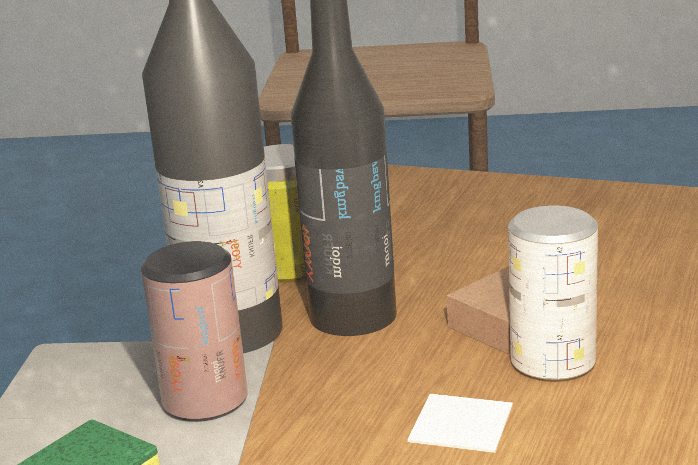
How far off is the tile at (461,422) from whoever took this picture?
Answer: approx. 84 centimeters
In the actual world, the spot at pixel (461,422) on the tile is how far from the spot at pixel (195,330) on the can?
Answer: approx. 20.3 centimeters
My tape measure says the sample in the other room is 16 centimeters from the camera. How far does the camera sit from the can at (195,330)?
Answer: approx. 83.2 centimeters
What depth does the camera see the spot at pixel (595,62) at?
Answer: approx. 336.6 centimeters
